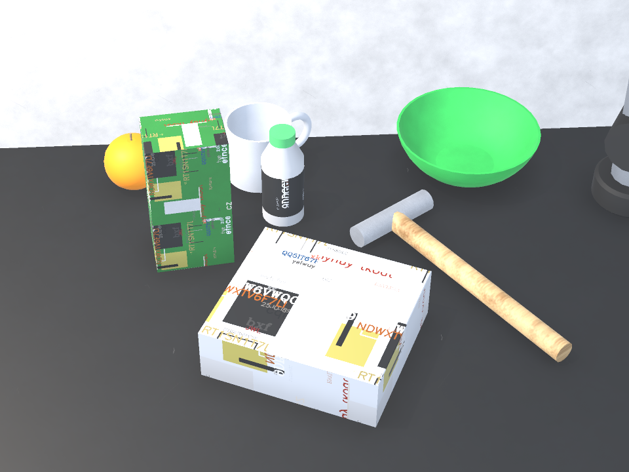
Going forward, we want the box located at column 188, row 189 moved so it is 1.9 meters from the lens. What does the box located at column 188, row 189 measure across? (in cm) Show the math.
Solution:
Distance ≈ 136.4 cm
Endpoints: (147, 194), (230, 185)
Size in the image = √((230 − 147)² + (194 − 185)²) = 83 px
Focal length ≈ 1250 px
Real size = distance × size in the image ÷ focal length = 136.4 × 83 ÷ 1250 = 9.1 cm
